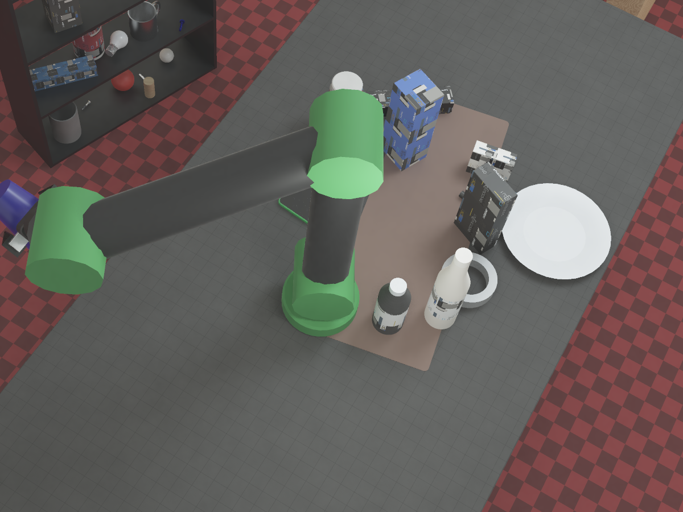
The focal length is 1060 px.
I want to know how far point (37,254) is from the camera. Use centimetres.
147cm
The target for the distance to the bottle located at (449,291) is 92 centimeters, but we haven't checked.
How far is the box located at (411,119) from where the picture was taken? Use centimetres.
200cm
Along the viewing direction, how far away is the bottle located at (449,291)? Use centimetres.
186cm
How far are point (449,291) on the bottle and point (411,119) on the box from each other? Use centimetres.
36cm
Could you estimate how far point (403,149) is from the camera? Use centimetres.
209cm
